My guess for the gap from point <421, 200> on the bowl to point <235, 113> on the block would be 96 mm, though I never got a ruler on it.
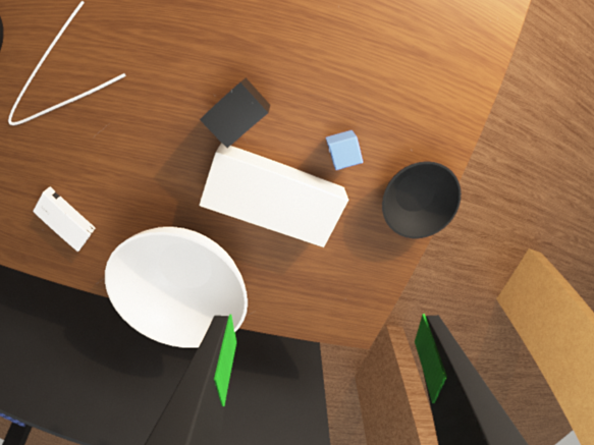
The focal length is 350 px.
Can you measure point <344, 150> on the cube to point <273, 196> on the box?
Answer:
96 mm.
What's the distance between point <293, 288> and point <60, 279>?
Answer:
399 mm.
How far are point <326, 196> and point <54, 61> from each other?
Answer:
390 mm.
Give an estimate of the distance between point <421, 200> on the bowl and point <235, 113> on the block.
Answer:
263 mm.
